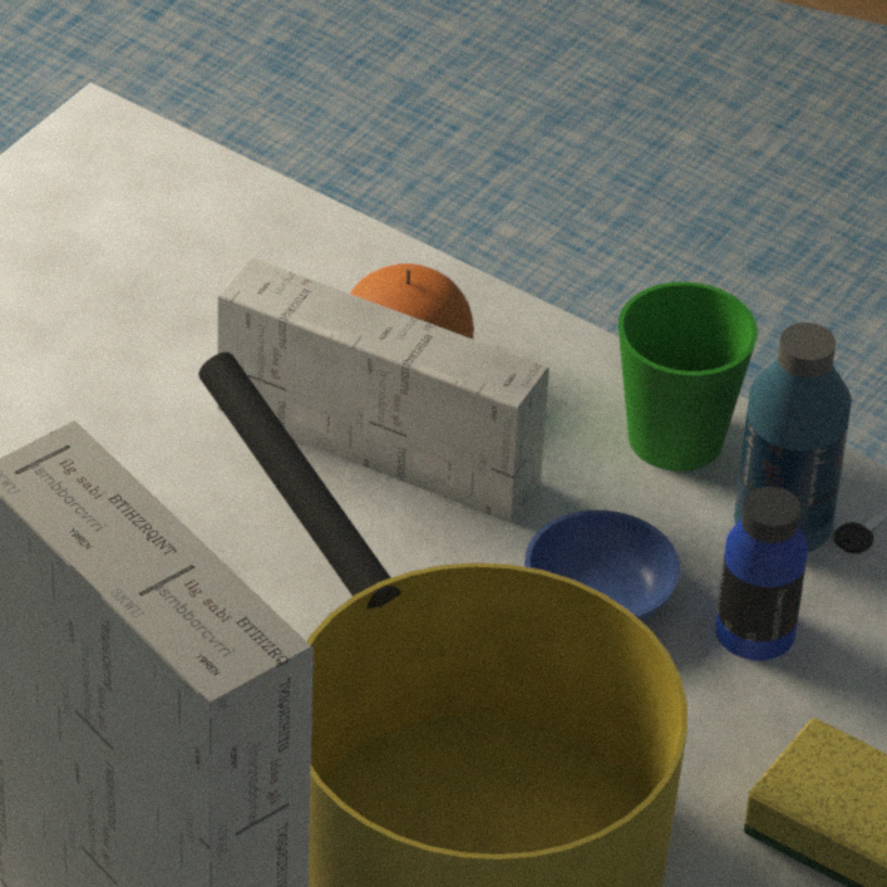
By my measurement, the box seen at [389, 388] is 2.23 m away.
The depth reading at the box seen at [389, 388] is 2.23 m.
